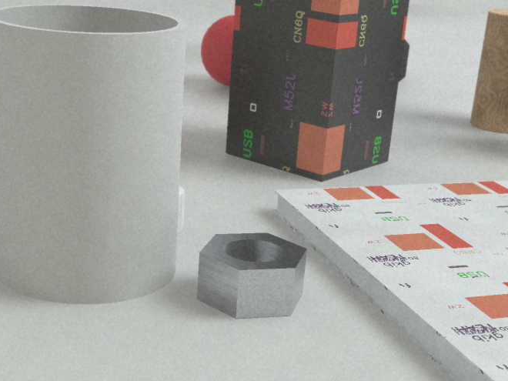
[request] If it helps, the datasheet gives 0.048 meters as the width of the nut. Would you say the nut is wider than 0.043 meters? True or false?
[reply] True
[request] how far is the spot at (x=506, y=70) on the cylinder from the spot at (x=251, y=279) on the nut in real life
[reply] 0.448 meters
